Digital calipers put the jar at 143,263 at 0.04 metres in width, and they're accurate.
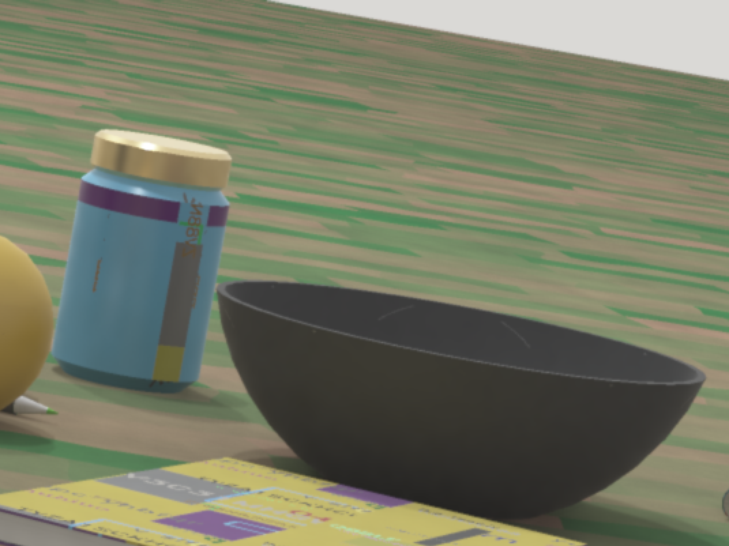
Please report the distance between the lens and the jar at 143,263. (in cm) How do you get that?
Physical size ≈ 4.0 cm (your figure)
Endpoints: (70, 250), (215, 275)
Apparent size = √((215 - 70)² + (275 - 250)²) = 147 px
Focal length ≈ 4150 px
Distance from the camera = focal length · physical size / apparent size = 4150 · 4.0 / 147 = 112.9 cm
